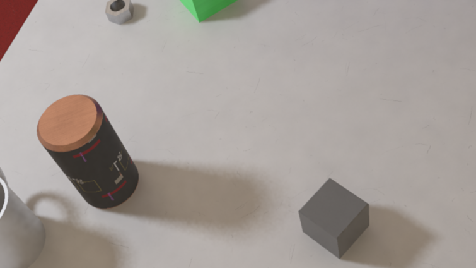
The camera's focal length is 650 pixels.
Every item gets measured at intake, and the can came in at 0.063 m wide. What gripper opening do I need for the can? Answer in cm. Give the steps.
True size = 6.3 cm (as stated)
Answer: 6.3 cm
